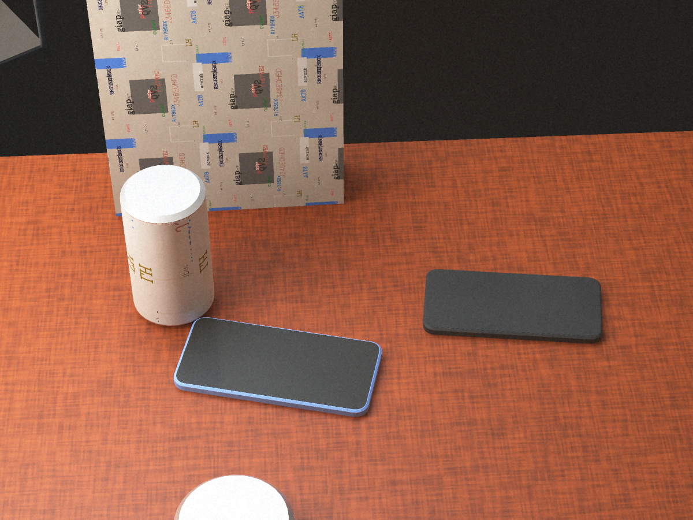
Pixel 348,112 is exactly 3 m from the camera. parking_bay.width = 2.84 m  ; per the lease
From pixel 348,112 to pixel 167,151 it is 1.44 m.
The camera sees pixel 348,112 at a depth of 3 m.
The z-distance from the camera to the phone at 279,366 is 1.48 m.
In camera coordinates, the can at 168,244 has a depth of 1.45 m.
